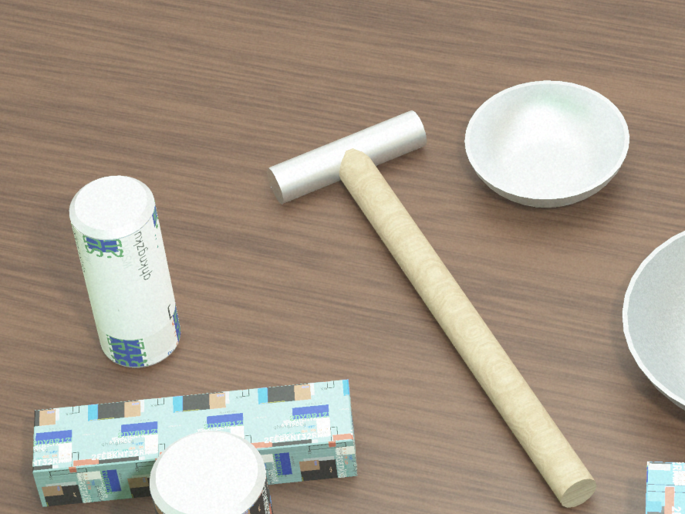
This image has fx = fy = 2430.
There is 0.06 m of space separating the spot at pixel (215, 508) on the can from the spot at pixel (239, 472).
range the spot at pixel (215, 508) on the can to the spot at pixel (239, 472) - 0.06 m.
